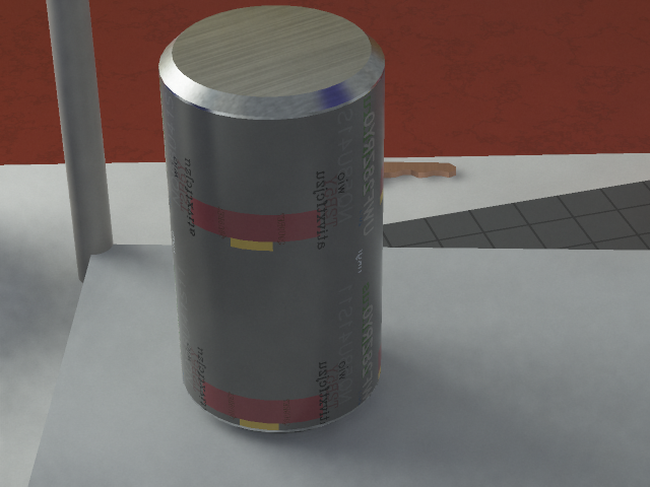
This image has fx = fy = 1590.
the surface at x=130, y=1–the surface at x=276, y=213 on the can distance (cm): 199.5
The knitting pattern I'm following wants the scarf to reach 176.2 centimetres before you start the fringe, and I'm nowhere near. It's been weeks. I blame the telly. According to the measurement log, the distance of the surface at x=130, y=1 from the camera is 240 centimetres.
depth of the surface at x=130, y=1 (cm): 240
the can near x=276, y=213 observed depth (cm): 45.6
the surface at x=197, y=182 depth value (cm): 46
